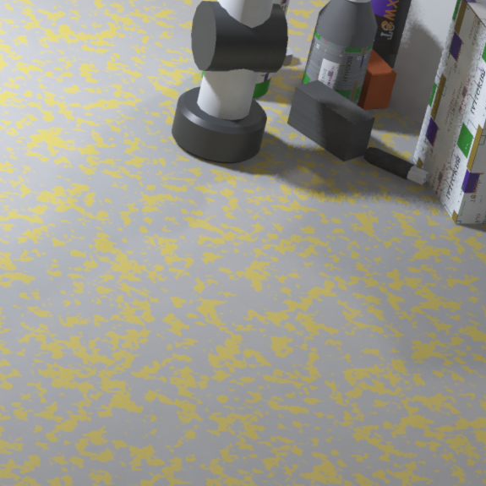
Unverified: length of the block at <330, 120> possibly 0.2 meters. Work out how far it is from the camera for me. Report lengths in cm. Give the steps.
Real size ≈ 7.5 cm
Opposite edges: (294, 96), (367, 144)
Apparent size = sqrt((367 - 294)^2 + (144 - 96)^2) = 87 px
Focal length ≈ 2350 px
Distance from the camera = focal length * real size / apparent size = 2350 * 7.5 / 87 = 202.6 cm
